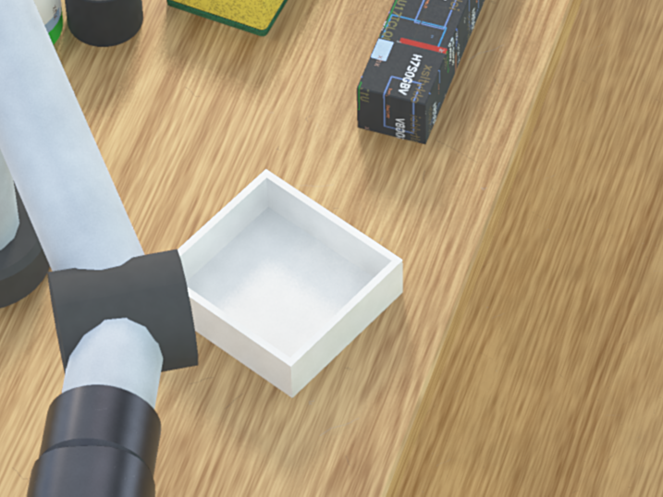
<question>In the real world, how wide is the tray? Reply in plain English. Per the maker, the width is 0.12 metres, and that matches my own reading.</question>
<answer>0.12 metres wide.</answer>
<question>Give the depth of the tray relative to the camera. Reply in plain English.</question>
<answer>The camera is 2.4 metres from the tray.</answer>
